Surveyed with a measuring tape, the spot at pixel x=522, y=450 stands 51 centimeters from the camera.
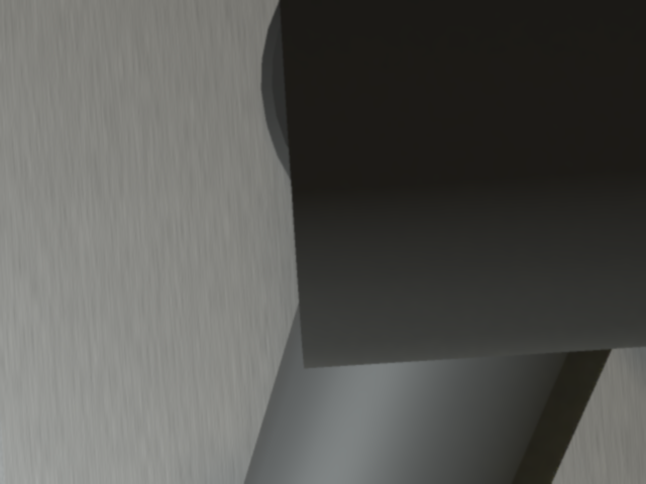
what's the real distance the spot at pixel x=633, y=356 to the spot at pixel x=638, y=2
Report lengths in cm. approximately 36.8 centimeters
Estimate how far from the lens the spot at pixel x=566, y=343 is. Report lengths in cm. approximately 47.7 centimeters
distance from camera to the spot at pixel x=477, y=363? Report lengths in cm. approximately 48.6 centimeters
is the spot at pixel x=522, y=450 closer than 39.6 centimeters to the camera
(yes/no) no
